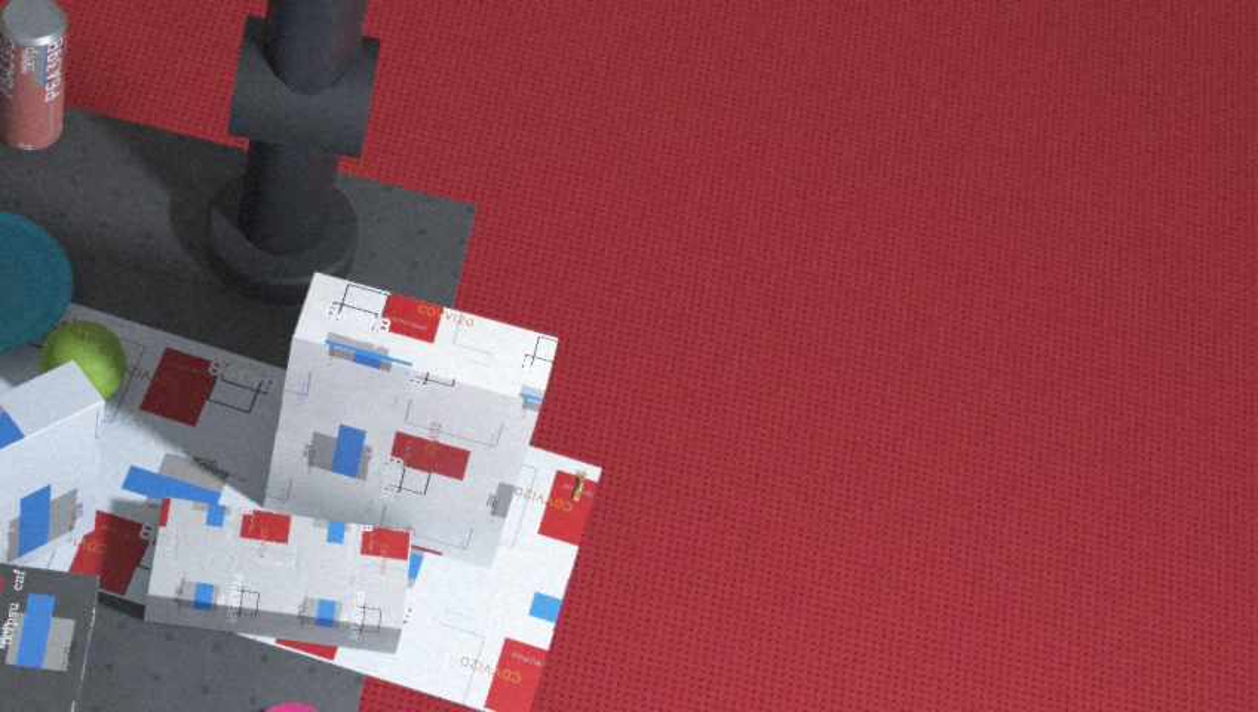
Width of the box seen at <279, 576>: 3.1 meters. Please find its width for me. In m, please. I think there's been a mix-up: it looks like 0.1 meters, not 3.1 meters.
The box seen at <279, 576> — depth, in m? 2 meters
